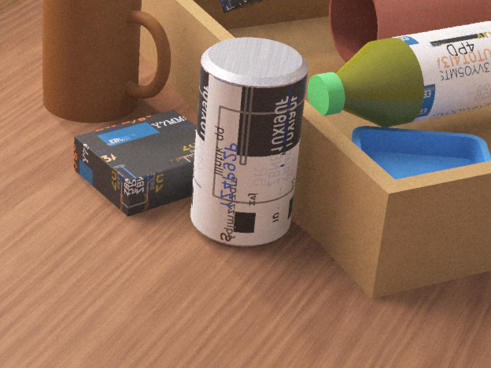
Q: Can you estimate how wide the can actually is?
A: I'd estimate 6.4 cm.
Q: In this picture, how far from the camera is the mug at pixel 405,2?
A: About 95.6 cm.
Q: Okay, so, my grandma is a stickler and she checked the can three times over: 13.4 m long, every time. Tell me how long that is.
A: About 13.4 cm, going by the photo. Is 13.4 m a typo?
